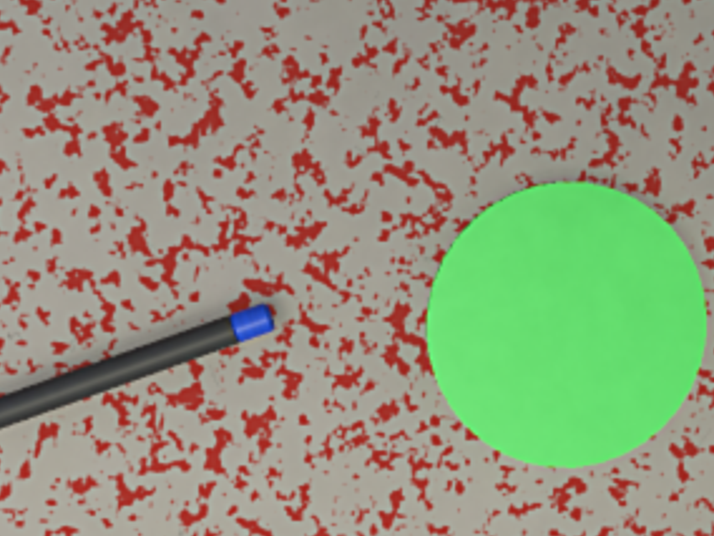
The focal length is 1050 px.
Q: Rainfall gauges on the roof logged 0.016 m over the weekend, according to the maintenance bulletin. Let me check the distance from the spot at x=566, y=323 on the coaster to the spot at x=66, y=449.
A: 0.182 m.
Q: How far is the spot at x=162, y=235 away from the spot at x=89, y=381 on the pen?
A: 0.055 m.
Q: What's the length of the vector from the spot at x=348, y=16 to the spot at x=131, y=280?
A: 0.12 m.
